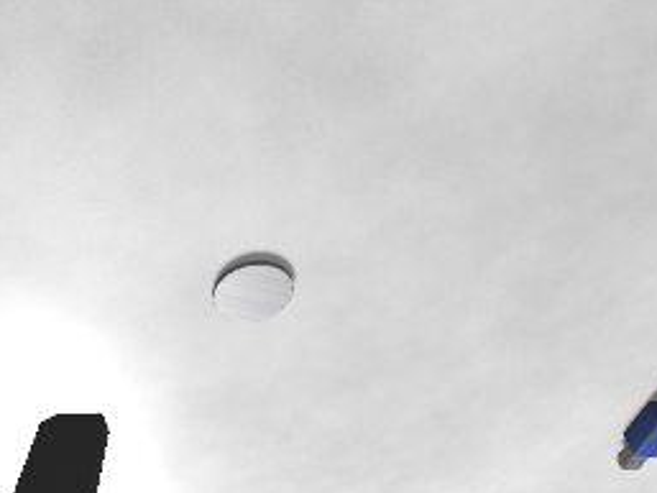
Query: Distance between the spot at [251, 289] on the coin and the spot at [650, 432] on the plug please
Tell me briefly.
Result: About 178 millimeters, straight-line.
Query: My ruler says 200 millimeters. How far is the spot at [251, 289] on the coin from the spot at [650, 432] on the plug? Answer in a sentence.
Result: You said it's 200 millimeters.
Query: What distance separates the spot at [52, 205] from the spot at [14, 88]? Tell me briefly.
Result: Straight line: 39 millimeters.
